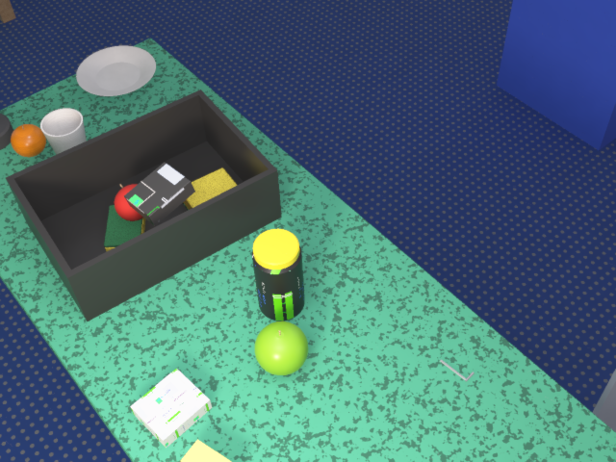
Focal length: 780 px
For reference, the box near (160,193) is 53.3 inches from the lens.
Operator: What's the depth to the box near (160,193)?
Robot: 53.3 inches.
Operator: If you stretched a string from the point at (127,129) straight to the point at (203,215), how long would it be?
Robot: About 10.3 inches.
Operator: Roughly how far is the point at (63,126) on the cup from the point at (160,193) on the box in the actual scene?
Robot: About 14 inches.
